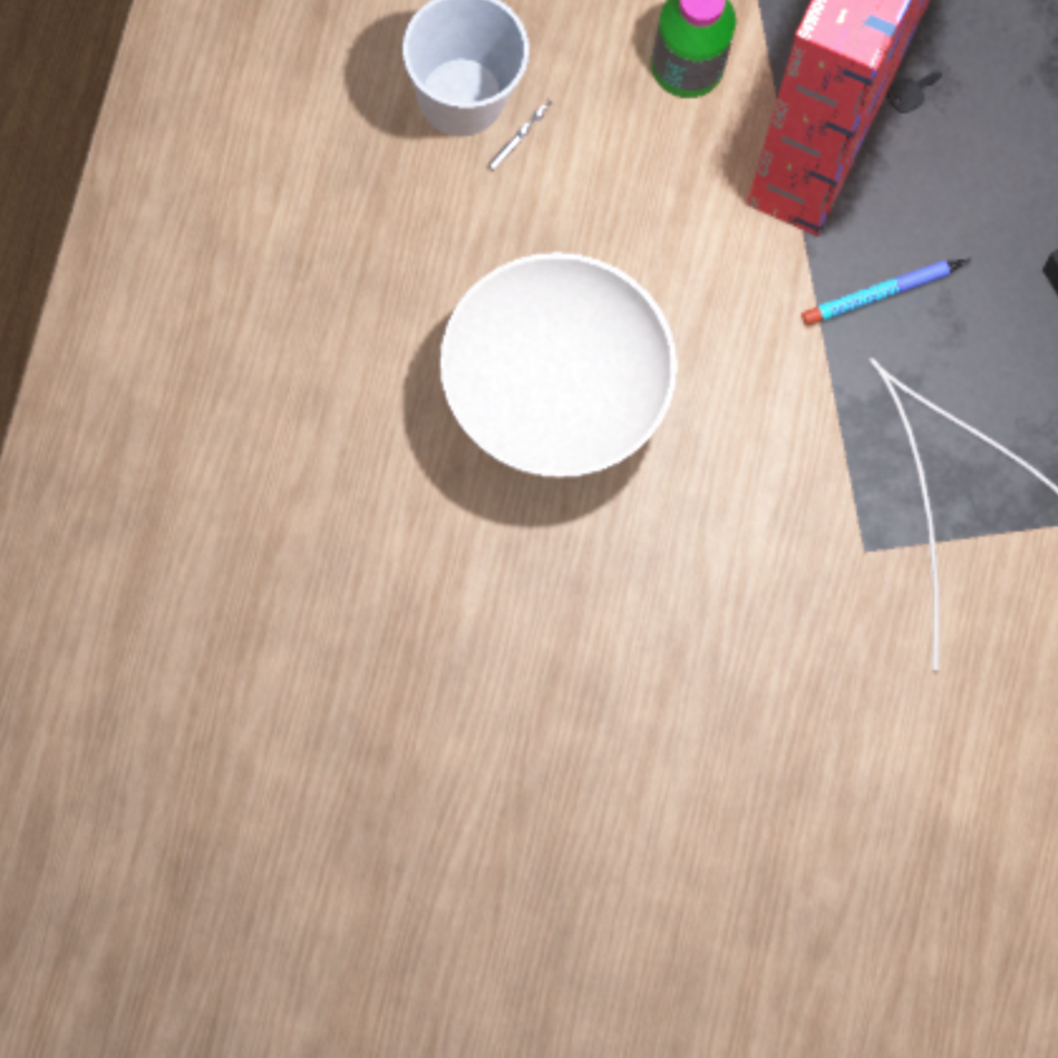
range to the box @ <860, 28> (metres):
2.45
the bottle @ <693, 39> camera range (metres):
2.68
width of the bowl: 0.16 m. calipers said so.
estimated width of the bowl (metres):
0.16
